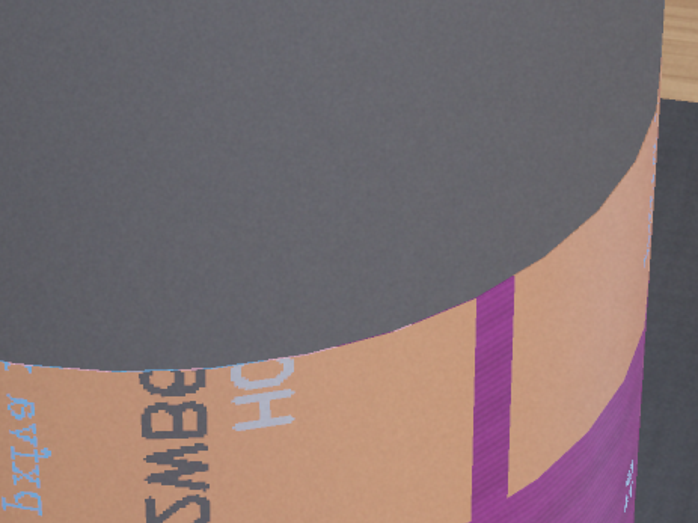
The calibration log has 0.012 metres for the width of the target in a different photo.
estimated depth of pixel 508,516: 0.262 metres
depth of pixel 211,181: 0.23 metres
